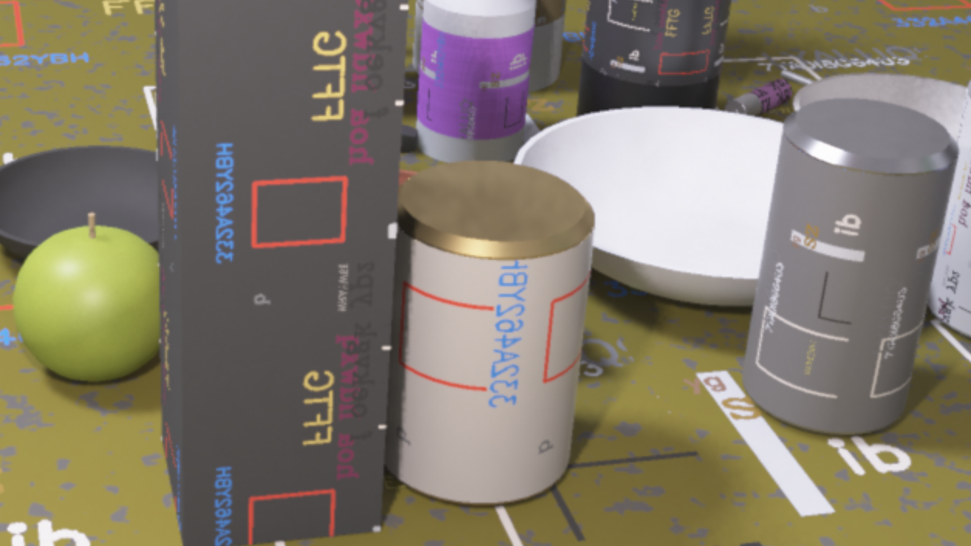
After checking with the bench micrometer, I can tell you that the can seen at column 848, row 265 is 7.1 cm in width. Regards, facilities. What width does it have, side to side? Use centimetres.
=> 7.1 cm
